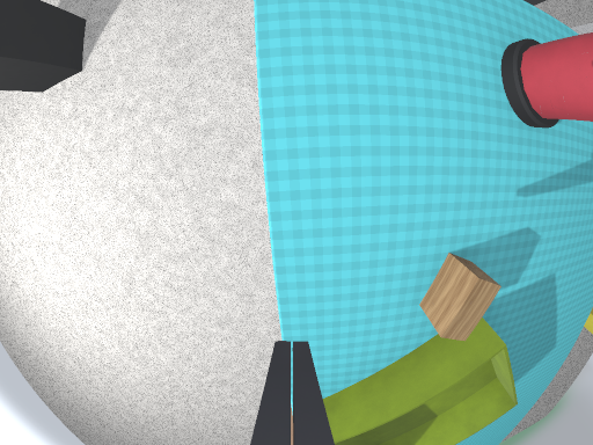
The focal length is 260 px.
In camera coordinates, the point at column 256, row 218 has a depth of 116.2 cm.
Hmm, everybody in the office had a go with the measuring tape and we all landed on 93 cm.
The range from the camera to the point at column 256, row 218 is 93 cm.
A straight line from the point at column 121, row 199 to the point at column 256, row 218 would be 57.8 cm long.
